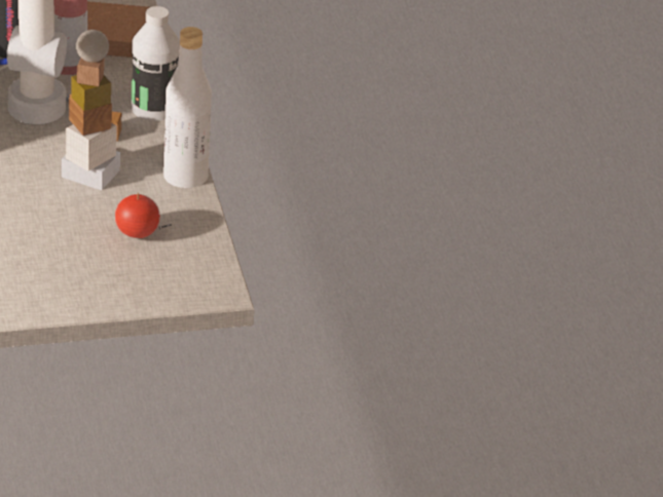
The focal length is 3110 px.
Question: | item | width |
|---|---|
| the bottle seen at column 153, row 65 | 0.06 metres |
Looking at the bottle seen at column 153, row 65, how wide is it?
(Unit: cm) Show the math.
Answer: True size = 6.0 cm (as stated)
No estimate is needed, so the answer is 6.0 cm.
